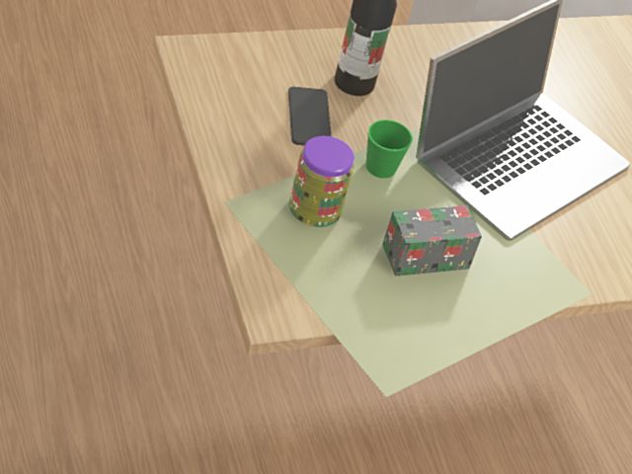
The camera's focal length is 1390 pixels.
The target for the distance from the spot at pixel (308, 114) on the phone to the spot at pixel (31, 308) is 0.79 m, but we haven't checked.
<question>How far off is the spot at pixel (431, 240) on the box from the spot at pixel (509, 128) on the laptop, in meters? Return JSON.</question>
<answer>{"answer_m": 0.41}</answer>
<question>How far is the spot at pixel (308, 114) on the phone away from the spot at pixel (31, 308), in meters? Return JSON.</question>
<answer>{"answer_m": 0.8}</answer>
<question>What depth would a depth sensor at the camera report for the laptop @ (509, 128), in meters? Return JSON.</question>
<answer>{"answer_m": 2.48}</answer>
